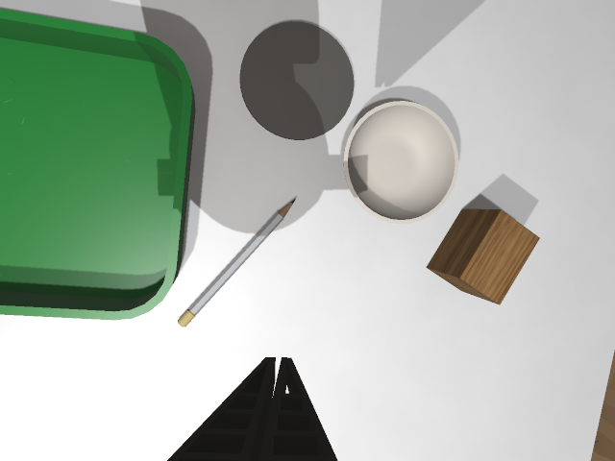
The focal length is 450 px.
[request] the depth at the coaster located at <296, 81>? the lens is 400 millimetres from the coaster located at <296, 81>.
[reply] 400 millimetres.
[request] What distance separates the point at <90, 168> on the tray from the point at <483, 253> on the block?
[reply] 340 millimetres.
